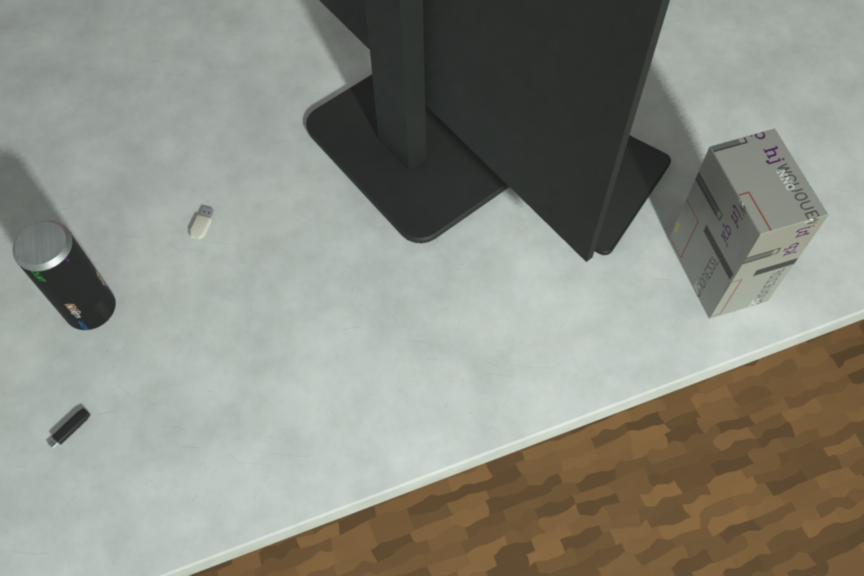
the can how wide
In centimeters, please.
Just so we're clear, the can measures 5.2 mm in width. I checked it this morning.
That 5.2 mm doesn't fit this picture. I'd estimate 5.2 cm.
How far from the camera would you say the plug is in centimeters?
approx. 86.6 cm
